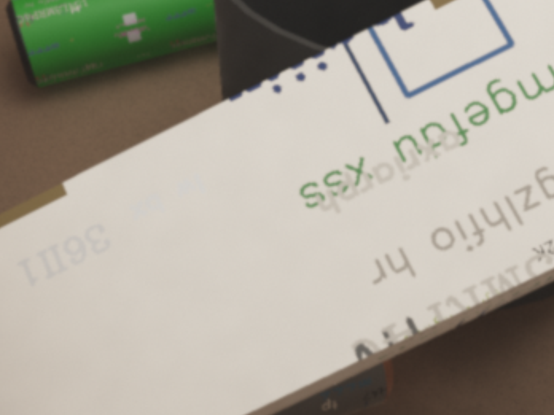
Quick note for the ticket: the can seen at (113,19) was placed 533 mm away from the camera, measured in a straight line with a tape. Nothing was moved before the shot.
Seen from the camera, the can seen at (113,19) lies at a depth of 533 mm.
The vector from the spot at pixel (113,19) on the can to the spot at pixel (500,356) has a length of 300 mm.
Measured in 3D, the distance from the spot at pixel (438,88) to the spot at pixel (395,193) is 30 mm.
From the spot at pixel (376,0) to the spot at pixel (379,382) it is 235 mm.
